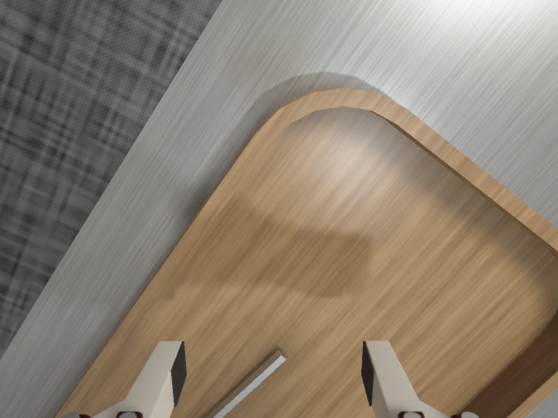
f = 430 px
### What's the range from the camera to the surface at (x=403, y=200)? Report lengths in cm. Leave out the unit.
18.4

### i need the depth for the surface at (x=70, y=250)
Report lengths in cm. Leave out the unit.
19.4

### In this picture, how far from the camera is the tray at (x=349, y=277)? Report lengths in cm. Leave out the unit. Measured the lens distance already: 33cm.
33

